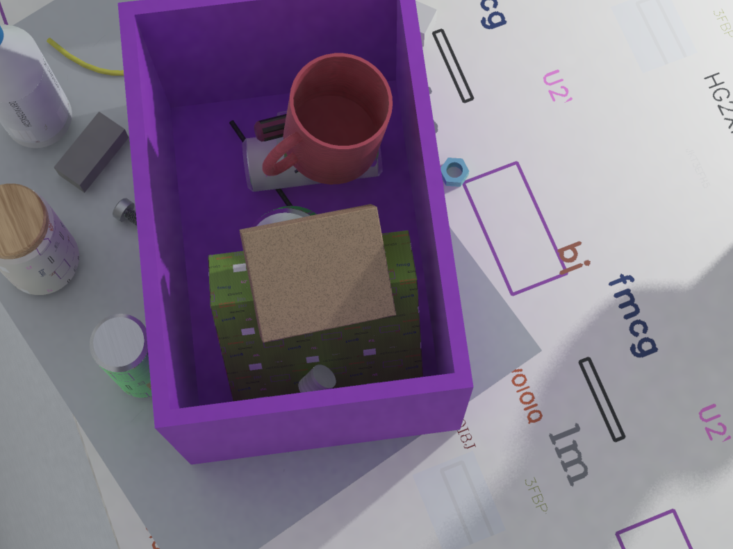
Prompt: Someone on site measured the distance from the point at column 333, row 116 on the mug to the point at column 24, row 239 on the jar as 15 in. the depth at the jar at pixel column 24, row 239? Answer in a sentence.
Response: The camera is 64.1 in from the jar at pixel column 24, row 239.

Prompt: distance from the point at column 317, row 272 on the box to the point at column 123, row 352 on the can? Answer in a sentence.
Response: I get 9.8 in.

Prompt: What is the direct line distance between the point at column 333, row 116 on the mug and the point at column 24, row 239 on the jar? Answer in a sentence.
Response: It comes to 15 in.

